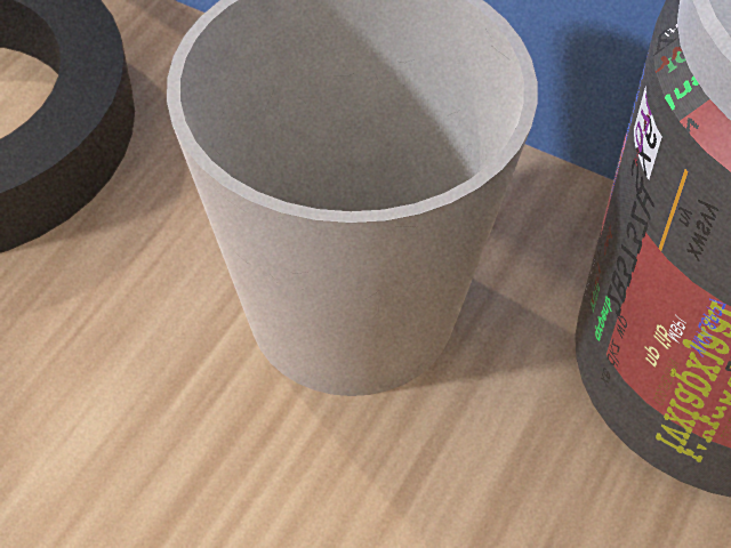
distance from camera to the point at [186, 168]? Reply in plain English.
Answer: Along the camera's viewing axis, the point at [186, 168] is 0.372 m out.
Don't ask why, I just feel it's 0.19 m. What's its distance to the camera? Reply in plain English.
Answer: Measured from the camera, the point at [186, 168] is 0.372 m away.
